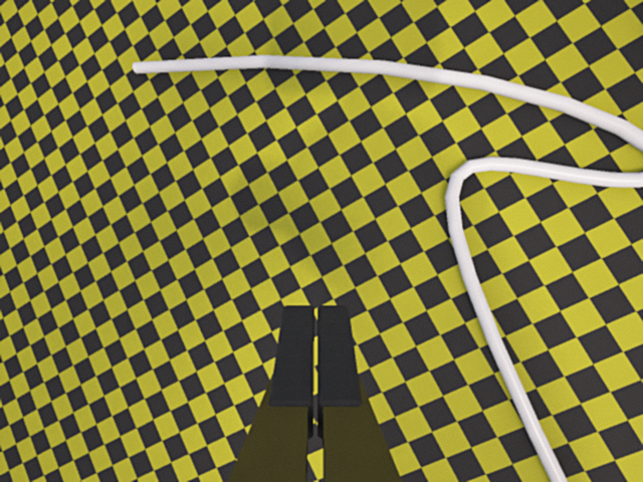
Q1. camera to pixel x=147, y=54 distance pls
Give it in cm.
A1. 19 centimeters.

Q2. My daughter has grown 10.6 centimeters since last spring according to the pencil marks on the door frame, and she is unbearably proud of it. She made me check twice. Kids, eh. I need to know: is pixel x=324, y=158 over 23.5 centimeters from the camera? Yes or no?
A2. No.

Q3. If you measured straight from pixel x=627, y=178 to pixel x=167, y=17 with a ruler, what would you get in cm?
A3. 21.4 centimeters.

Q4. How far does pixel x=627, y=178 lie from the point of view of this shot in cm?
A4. 13.1 centimeters.

